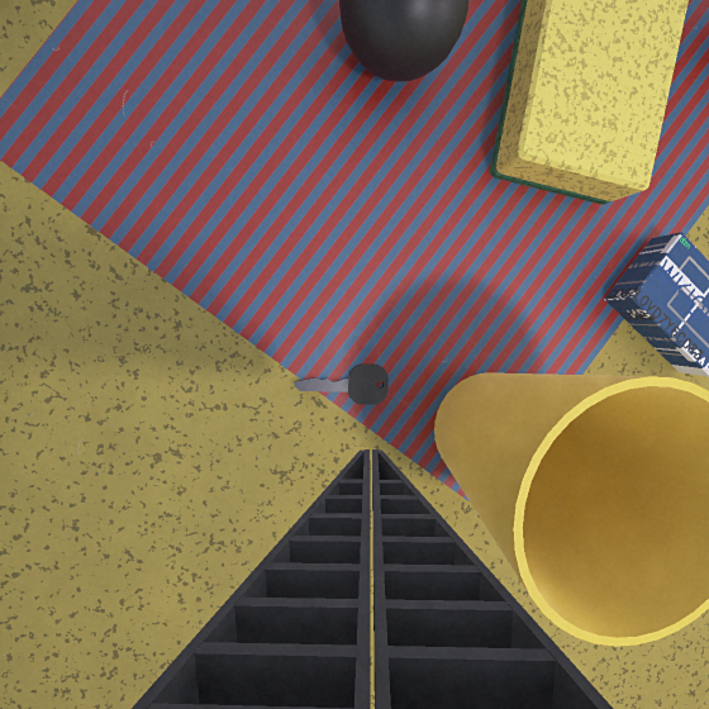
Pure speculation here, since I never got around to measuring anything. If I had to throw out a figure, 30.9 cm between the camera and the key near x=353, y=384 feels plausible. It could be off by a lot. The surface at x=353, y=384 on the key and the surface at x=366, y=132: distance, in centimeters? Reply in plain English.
My estimate is 13.1 cm.
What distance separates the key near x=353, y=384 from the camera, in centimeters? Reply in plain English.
I'd estimate 22.4 cm.
